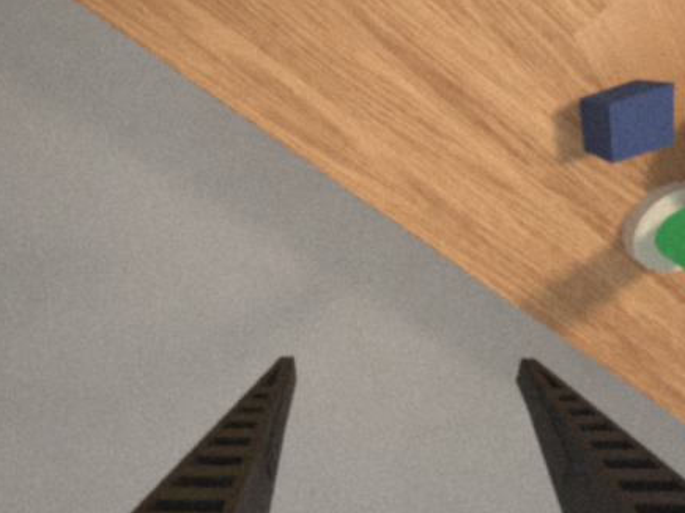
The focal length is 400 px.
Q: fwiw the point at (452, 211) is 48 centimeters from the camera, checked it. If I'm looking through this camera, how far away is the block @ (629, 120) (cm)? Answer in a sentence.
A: The camera is 36.5 centimeters from the block @ (629, 120).
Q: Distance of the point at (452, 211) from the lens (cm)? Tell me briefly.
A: 48 centimeters.
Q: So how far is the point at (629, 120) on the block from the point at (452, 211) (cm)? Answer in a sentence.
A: I get 19.7 centimeters.
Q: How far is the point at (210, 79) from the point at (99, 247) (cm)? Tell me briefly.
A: 142.8 centimeters
